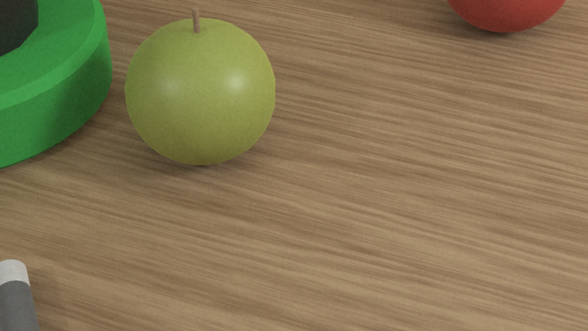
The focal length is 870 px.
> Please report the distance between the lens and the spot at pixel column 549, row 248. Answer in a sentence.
Seen from the camera, the spot at pixel column 549, row 248 lies at a depth of 327 mm.
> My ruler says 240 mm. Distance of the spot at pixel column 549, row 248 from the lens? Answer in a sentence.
The camera is separated from the spot at pixel column 549, row 248 by 240 mm.
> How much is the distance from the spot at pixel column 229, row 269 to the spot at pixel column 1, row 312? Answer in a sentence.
The spot at pixel column 229, row 269 and the spot at pixel column 1, row 312 are 59 mm apart.
